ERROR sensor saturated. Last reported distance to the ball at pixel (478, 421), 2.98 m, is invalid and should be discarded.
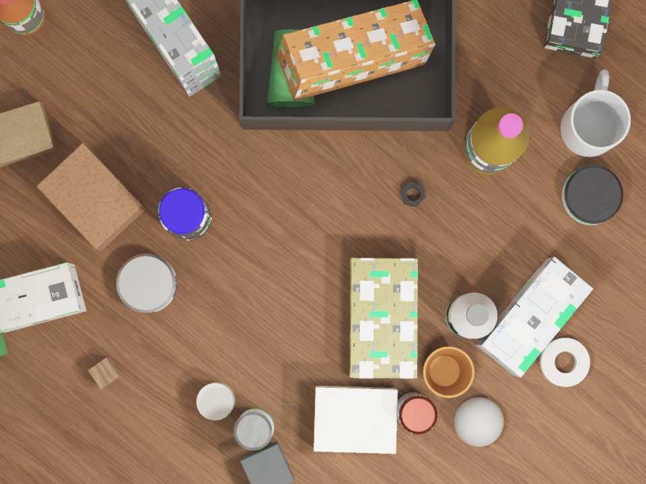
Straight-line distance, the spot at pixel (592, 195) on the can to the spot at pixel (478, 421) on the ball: 0.37 m.
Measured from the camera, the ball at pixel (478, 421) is 2.48 m away.
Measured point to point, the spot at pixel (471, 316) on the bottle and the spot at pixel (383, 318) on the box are 0.15 m apart.
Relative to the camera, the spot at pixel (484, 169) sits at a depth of 2.49 m.
